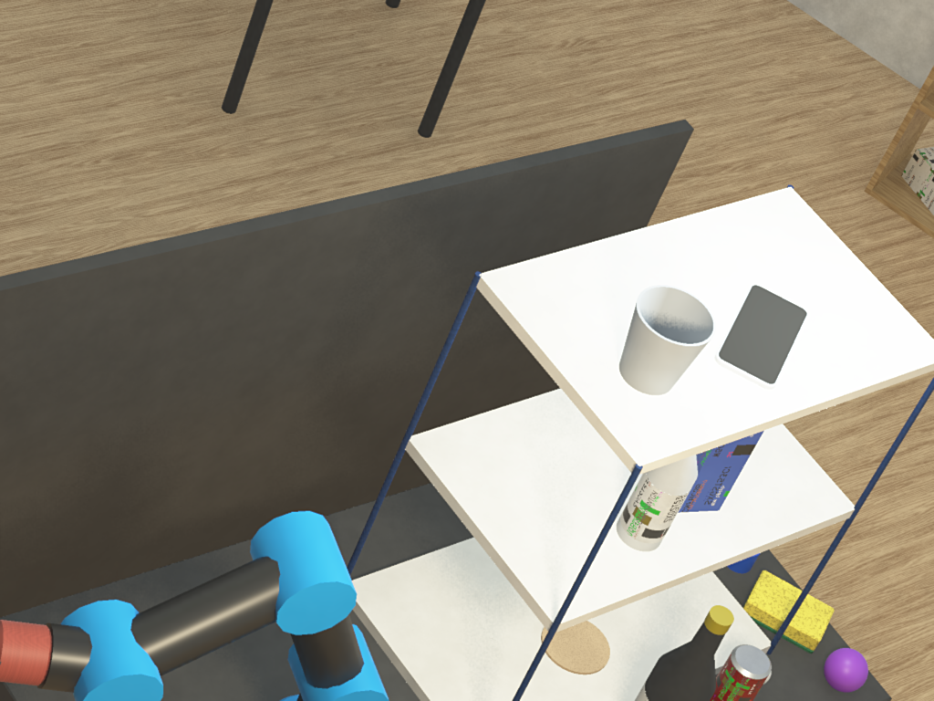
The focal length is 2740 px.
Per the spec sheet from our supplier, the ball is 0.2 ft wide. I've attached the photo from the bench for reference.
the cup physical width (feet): 0.3
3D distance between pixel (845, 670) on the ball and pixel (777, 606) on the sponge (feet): 0.5
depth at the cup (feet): 10.5
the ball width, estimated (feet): 0.2
